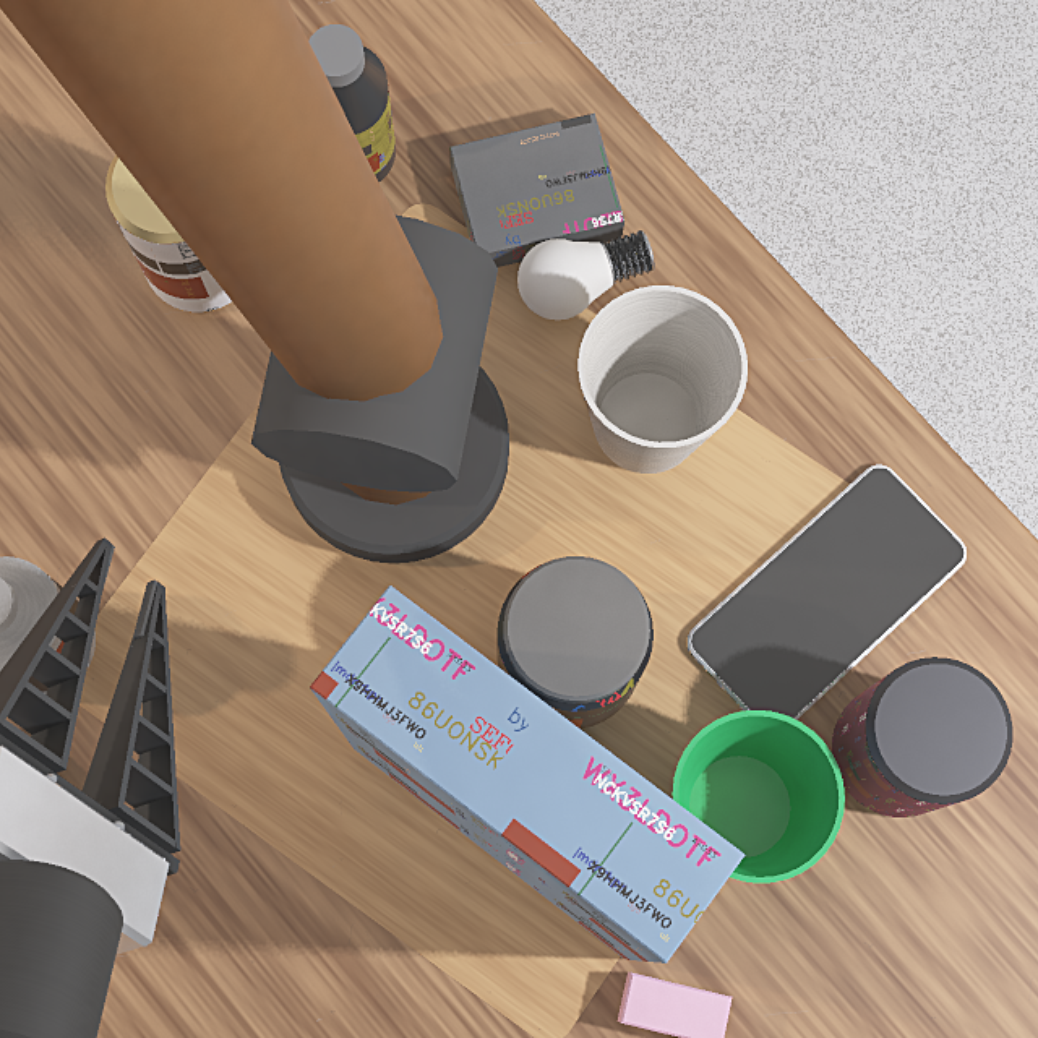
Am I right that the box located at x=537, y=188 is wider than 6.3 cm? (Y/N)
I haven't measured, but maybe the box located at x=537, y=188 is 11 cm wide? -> Y
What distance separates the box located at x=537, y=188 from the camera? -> ~112.2 cm
